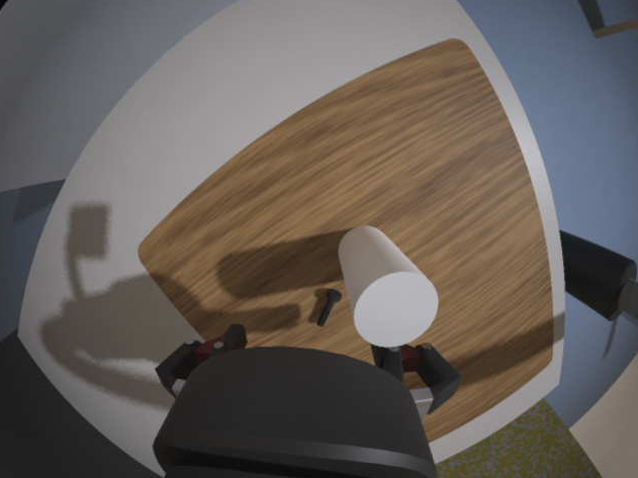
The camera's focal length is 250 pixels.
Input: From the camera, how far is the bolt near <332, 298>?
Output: roughly 148 mm
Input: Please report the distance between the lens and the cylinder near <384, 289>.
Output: roughly 80 mm
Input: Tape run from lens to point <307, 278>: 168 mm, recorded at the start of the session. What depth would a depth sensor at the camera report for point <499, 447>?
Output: roughly 296 mm
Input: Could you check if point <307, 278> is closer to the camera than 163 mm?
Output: no
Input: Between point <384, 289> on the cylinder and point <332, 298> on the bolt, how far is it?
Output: roughly 78 mm
